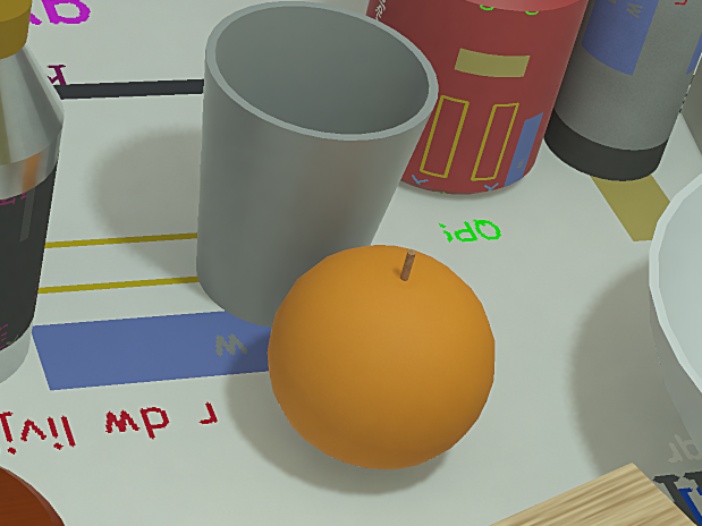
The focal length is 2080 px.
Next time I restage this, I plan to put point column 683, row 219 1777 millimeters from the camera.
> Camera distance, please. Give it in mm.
679 millimeters
